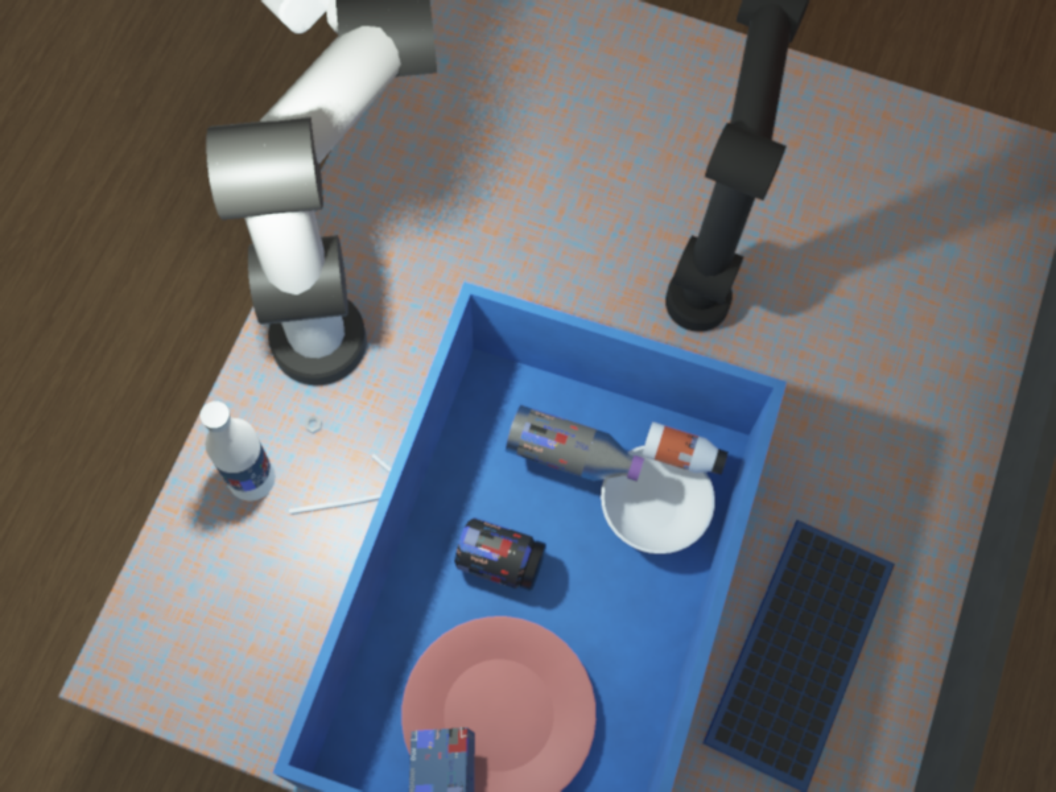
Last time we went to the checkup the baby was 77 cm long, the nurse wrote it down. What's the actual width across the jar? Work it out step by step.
Distance ≈ 158.2 cm
Opposite edges: (491, 580), (508, 529)
Size in pixels = √((508 - 491)² + (580 - 529)²) = 54 px
Focal length ≈ 1320 px
True size = distance × size in pixels / focal length = 158.2 × 54 / 1320 = 6.5 cm
